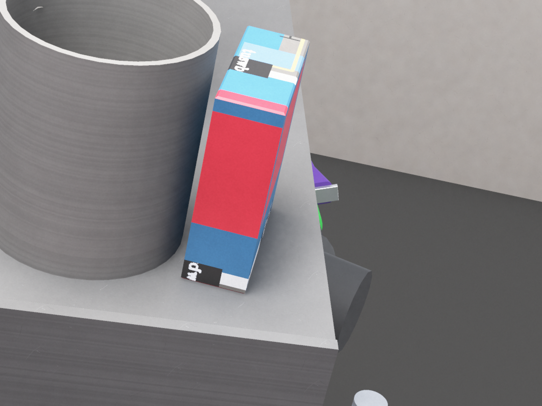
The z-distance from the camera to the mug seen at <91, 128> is 46 cm.
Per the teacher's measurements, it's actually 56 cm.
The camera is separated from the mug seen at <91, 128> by 56 cm.
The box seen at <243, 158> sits 58 cm from the camera.
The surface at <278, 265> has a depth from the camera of 65 cm.
